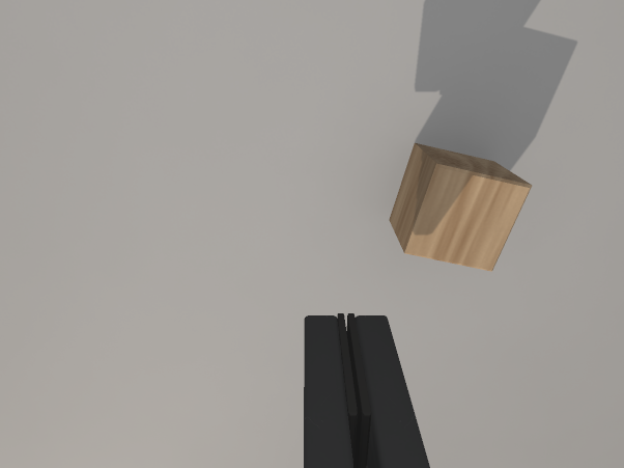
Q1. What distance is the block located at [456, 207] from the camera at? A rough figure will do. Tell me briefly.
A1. About 12cm from the camera.

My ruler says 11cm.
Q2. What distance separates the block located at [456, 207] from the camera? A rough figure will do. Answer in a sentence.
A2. I'll go with the given 11cm.

